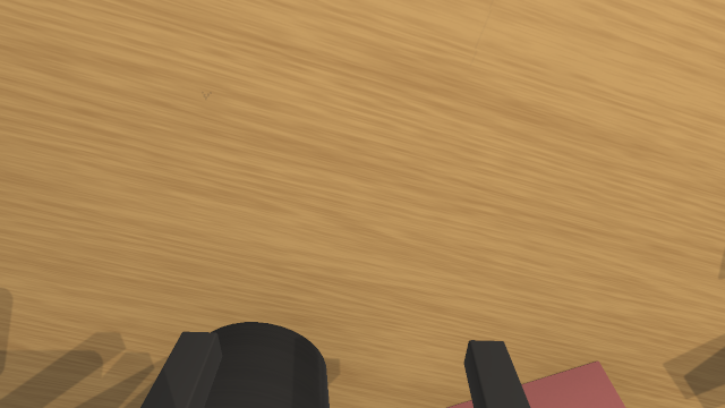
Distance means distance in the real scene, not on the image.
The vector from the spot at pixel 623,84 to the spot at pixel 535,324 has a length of 0.09 m.
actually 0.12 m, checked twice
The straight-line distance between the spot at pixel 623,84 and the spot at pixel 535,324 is 0.12 m.
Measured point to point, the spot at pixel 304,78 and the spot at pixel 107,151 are 0.08 m apart.
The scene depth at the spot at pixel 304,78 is 0.15 m.
